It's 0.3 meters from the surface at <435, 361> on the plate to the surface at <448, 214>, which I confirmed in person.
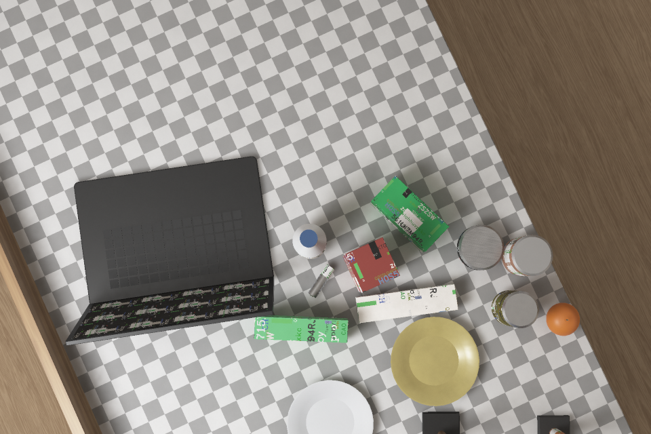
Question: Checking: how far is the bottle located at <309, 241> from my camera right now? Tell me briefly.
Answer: It's 1.8 meters away.

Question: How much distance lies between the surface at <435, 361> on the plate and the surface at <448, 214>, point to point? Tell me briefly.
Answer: It's 0.3 meters, as stated.

